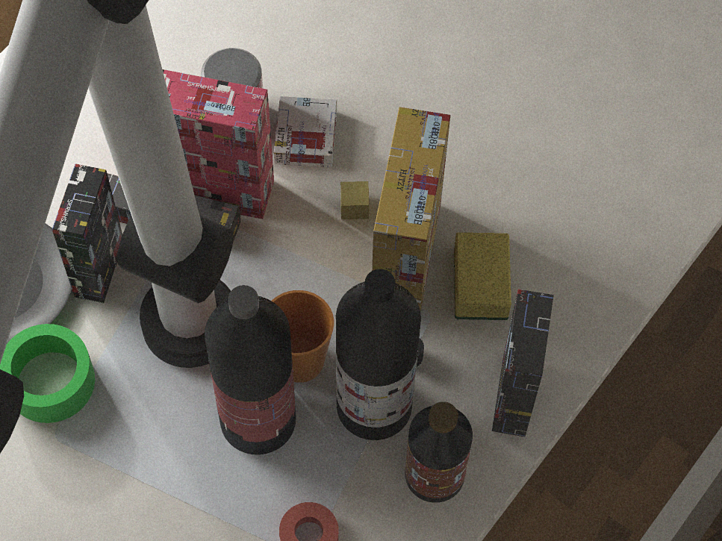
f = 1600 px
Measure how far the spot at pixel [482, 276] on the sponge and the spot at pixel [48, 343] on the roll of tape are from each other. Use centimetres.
52 cm

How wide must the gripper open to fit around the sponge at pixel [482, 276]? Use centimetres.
7 cm

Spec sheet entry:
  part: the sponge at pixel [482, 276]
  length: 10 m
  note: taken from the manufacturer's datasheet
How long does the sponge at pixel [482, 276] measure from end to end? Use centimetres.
I think there's been a mix-up: it looks like 10 cm, not 10 m.

